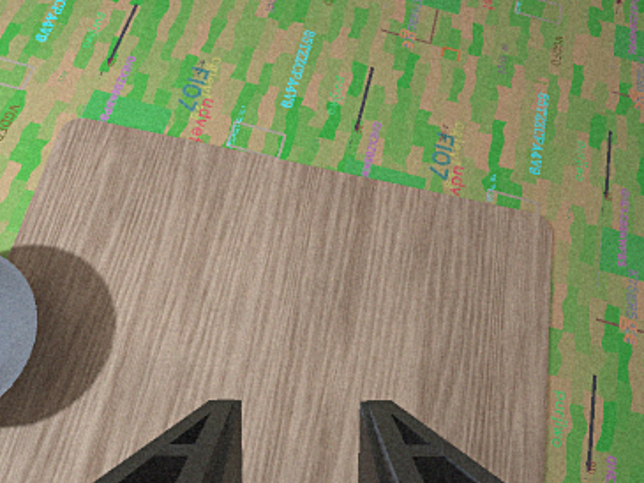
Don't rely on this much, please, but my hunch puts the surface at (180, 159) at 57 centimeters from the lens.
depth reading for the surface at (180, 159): 44 centimeters
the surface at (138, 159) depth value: 44 centimeters
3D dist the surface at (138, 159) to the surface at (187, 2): 16 centimeters
